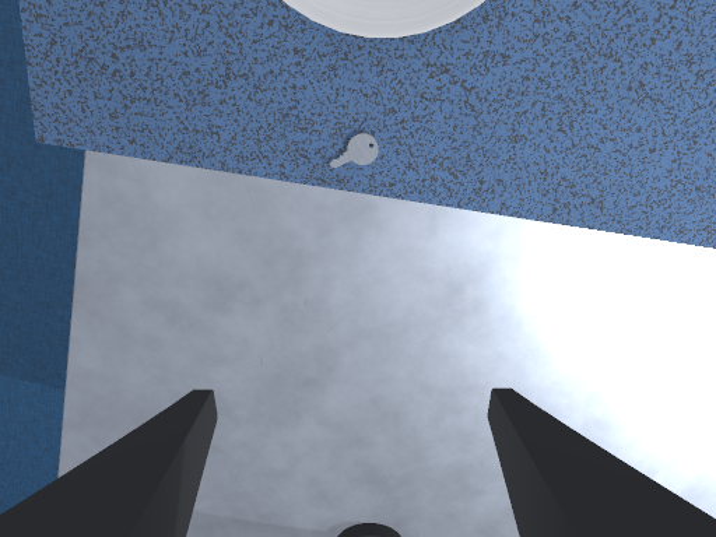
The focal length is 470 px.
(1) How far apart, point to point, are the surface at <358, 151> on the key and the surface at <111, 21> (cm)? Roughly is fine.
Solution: It's about 21 centimeters.
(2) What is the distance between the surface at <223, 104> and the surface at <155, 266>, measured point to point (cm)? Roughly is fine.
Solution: ~17 centimeters
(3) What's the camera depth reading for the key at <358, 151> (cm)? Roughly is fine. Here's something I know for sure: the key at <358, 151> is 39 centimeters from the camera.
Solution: Depth: 39 centimeters.
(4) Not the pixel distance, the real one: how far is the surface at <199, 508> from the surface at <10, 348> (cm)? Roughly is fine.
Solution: 118 centimeters
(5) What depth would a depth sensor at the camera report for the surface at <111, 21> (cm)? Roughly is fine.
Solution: That's 35 centimeters.
